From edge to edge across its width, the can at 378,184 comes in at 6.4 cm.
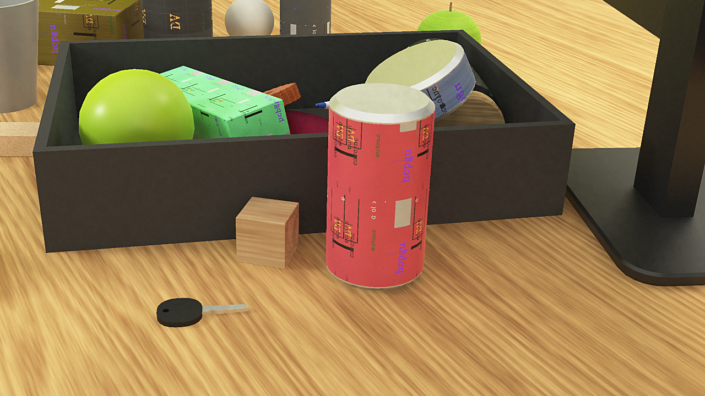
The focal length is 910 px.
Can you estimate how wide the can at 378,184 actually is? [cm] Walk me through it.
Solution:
Actual span ≈ 6.4 cm (from the question)
So the width is 6.4 cm.
